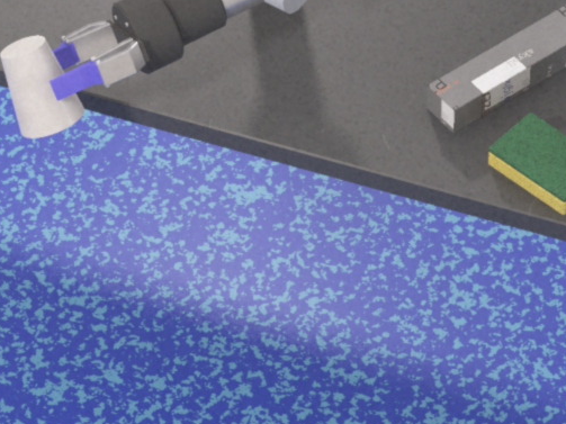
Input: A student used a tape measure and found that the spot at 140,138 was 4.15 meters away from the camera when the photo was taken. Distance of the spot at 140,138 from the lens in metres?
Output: 4.15
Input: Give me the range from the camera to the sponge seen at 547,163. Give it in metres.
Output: 3.25
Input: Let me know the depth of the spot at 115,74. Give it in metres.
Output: 3.21
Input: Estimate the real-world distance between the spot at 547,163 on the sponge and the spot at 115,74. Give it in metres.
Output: 0.39
